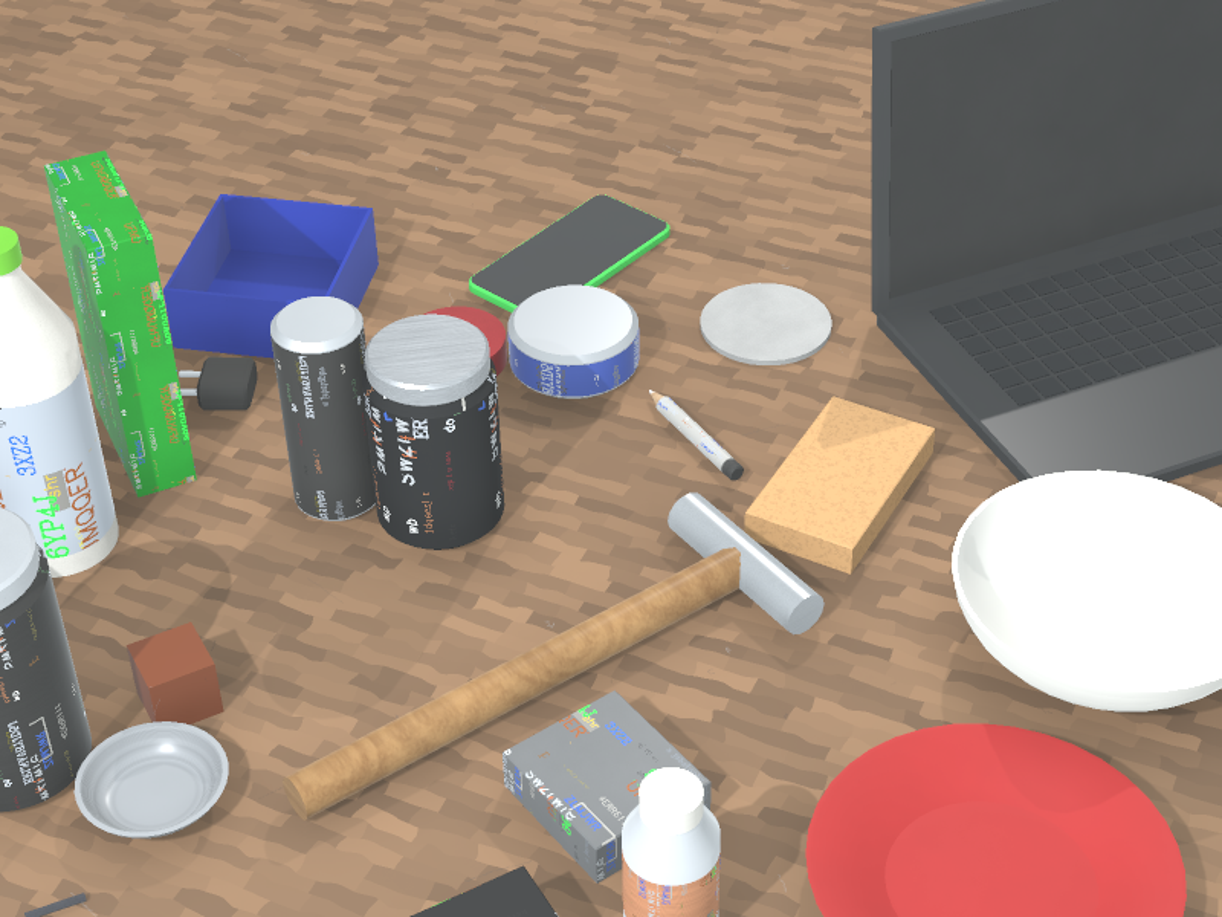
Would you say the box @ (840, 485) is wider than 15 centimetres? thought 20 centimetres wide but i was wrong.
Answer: No
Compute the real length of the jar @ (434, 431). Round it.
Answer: The overall length of the jar @ (434, 431) works out to 14 centimetres.
